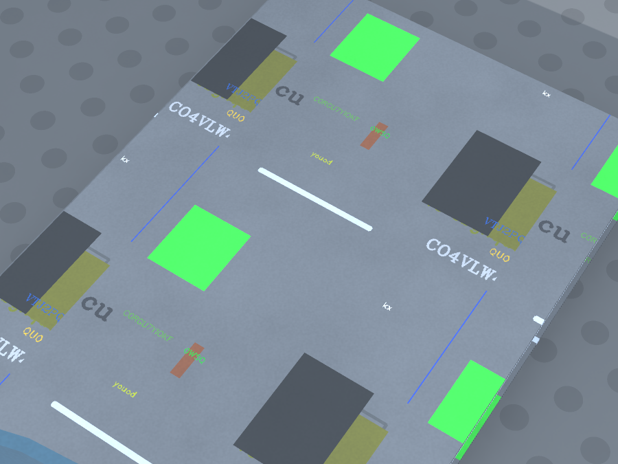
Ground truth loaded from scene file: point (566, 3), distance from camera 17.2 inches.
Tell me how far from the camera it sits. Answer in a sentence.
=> It's 17.2 inches, as stated.
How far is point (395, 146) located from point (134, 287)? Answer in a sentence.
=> I get 3.6 inches.
